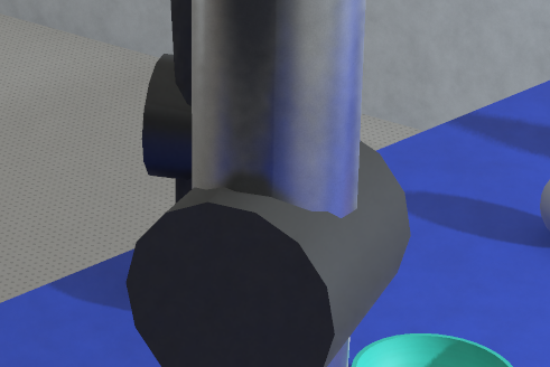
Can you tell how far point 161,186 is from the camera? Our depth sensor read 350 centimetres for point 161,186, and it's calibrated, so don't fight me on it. You said it's 350 centimetres.
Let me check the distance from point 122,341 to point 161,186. Straight line: 241 centimetres.
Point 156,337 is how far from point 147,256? Straight line: 4.4 centimetres.
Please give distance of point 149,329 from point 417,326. I get 41.2 centimetres.
